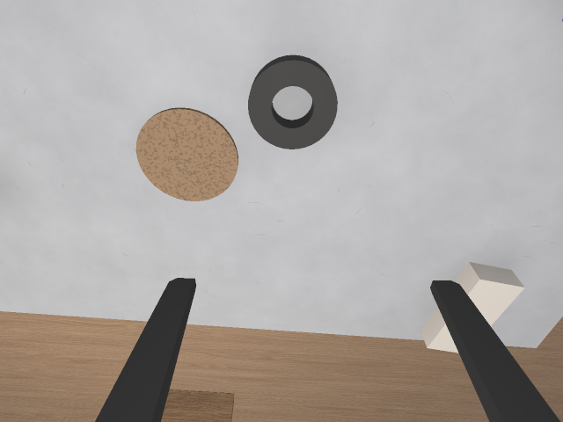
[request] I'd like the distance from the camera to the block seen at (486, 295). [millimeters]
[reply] 365 millimetres
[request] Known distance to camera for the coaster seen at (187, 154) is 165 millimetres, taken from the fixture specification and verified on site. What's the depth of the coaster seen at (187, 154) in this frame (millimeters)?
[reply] 165 millimetres
